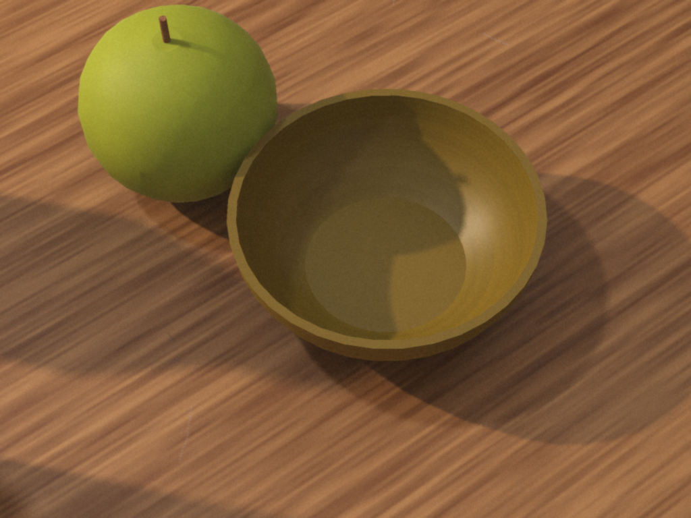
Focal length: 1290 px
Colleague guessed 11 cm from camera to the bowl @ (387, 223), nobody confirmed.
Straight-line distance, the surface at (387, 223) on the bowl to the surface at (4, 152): 14.5 cm.
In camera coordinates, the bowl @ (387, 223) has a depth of 45 cm.
